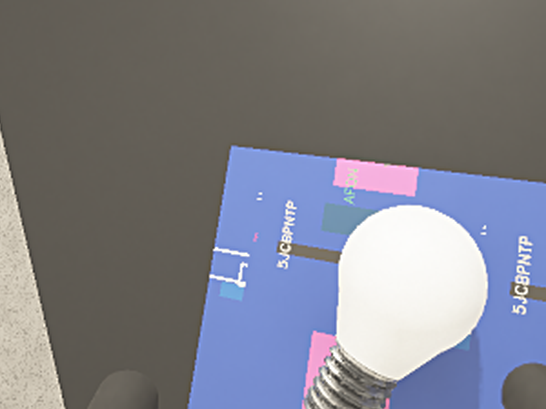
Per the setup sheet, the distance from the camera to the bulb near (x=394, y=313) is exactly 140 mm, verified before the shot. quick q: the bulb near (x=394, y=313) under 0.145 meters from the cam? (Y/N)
Y

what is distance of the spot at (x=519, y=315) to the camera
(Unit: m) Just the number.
0.17

